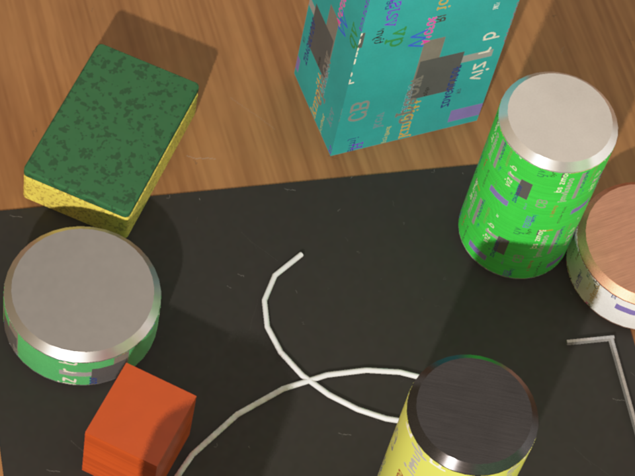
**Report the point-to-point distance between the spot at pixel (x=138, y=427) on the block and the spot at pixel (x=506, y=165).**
24 cm

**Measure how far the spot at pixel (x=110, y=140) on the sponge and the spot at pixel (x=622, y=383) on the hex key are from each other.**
32 cm

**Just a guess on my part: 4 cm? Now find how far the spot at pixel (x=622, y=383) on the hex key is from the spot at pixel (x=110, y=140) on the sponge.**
32 cm

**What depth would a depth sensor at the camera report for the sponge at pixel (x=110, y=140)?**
116 cm

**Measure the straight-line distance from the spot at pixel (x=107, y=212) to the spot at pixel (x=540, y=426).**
27 cm

